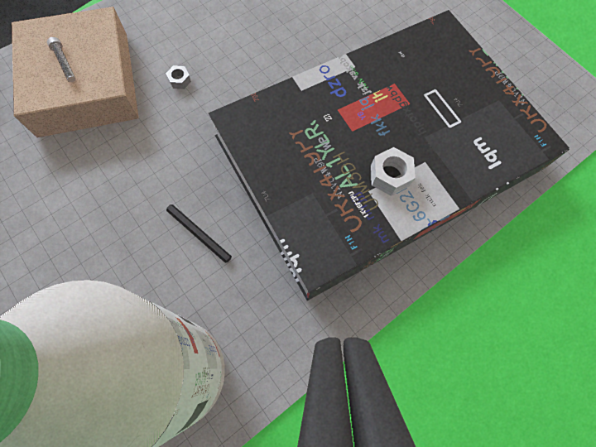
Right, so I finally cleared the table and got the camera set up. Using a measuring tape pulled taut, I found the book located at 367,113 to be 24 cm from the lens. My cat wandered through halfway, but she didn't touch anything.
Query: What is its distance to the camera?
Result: 24 cm
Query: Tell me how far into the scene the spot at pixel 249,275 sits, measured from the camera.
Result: approx. 22.9 cm
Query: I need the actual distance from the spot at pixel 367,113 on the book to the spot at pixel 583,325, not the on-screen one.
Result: approx. 17.5 cm
